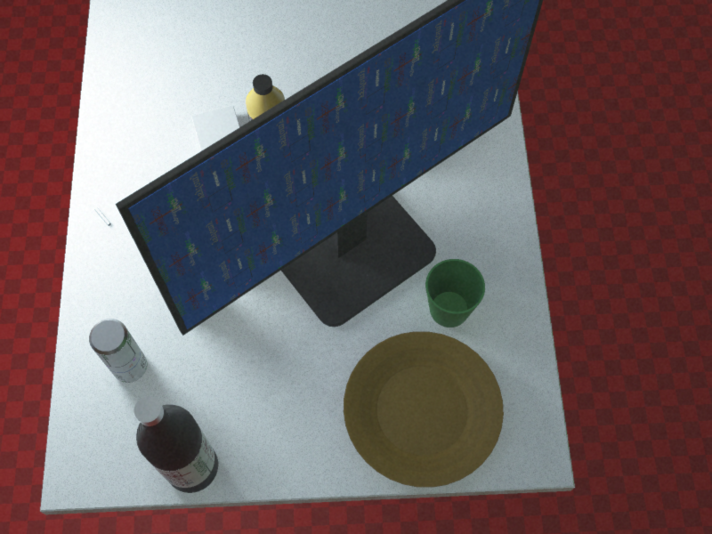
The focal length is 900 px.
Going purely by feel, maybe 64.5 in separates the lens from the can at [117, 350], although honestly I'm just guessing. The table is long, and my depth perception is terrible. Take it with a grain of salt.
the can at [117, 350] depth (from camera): 47.8 in
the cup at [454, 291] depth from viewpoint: 54.6 in
